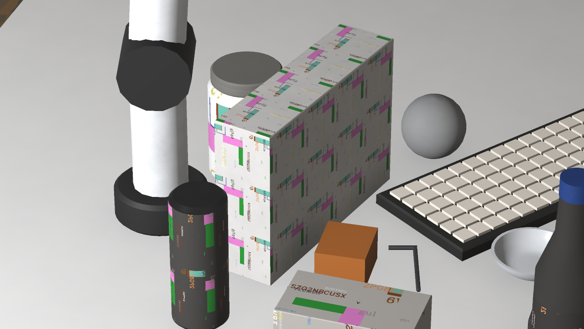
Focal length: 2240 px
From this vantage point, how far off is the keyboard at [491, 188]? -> 7.3 feet from the camera.
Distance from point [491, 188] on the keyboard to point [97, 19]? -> It's about 1.9 feet.
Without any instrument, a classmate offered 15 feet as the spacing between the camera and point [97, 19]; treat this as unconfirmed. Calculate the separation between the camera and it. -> The camera is 8.4 feet from point [97, 19].
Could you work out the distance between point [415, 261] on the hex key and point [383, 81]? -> Roughly 0.6 feet.
